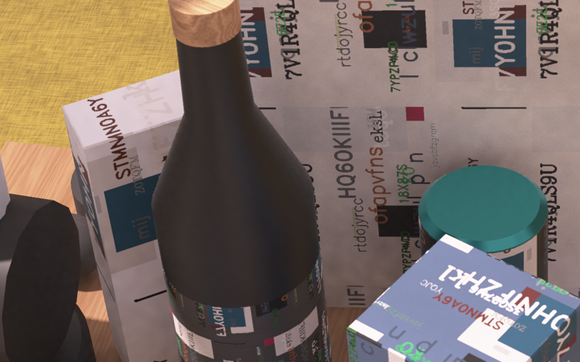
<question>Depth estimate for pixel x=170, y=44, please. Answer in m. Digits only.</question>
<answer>2.311</answer>
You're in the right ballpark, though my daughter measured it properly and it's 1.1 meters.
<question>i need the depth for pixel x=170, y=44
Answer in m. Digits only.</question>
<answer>1.1</answer>
